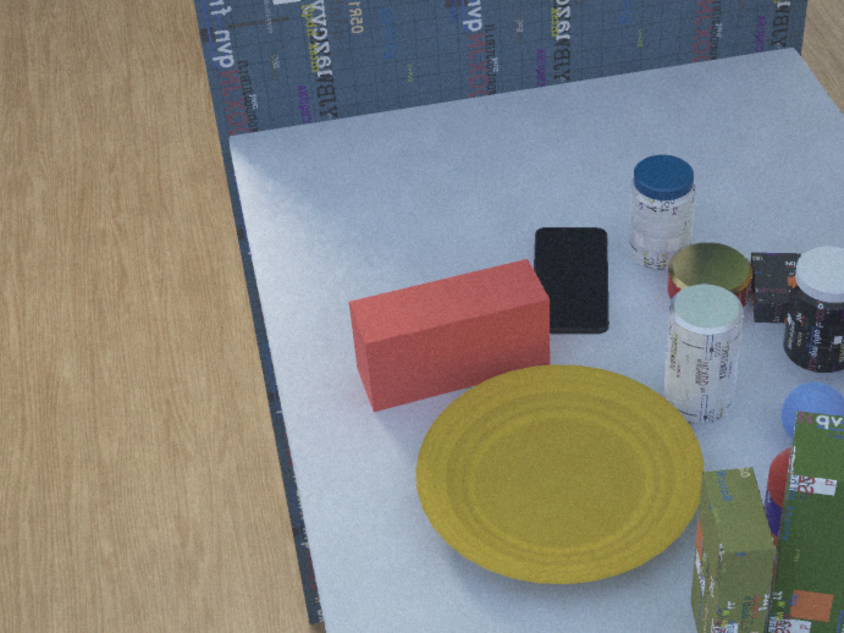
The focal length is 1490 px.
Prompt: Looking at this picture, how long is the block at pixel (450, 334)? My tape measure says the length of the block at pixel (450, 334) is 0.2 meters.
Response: 0.2 meters

